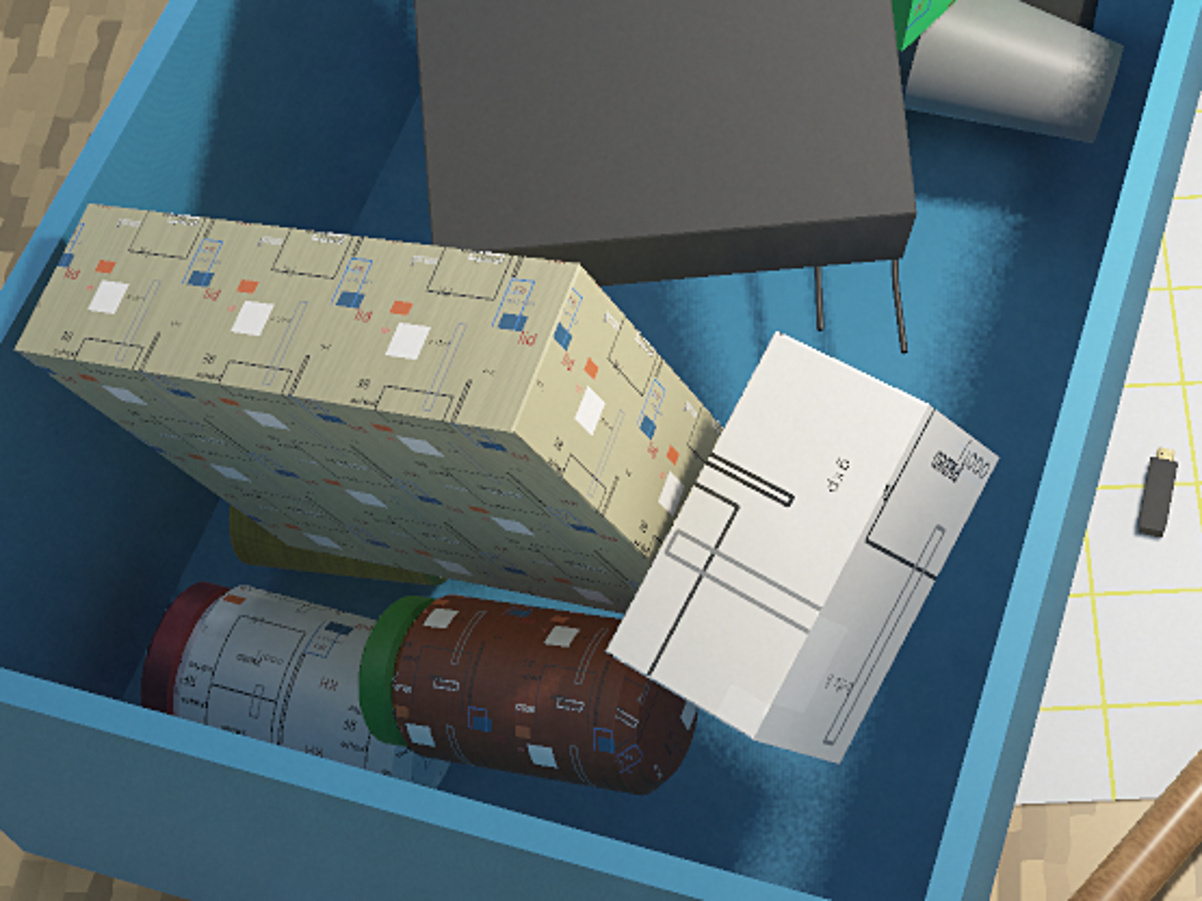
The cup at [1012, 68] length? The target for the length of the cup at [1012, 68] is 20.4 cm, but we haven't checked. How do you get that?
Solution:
Distance from the camera ≈ 98.0 cm
Endpoints: (921, 40), (1109, 93)
Apparent size = √((1109 - 921)² + (93 - 40)²) = 195 px
Focal length ≈ 2150 px
Actual size = distance from the camera × apparent size / focal length = 98.0 × 195 / 2150 = 8.9 cm
